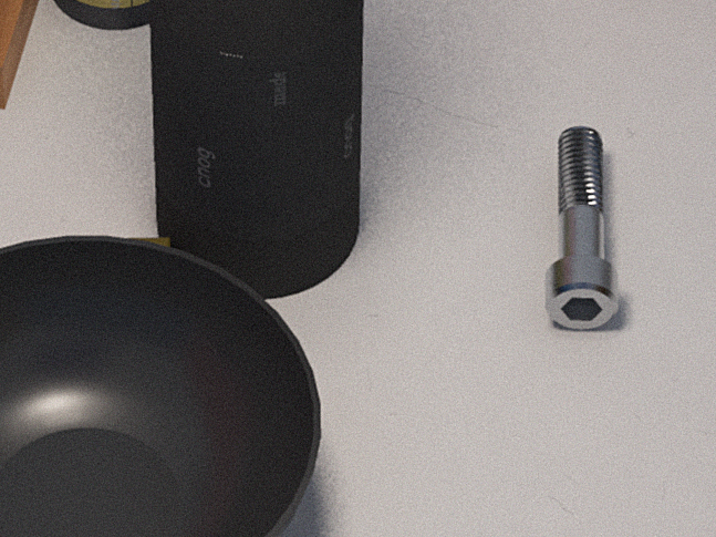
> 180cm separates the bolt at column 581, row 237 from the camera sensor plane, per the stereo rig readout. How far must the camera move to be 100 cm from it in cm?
80 cm.
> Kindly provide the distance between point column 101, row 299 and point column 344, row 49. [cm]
14 cm.
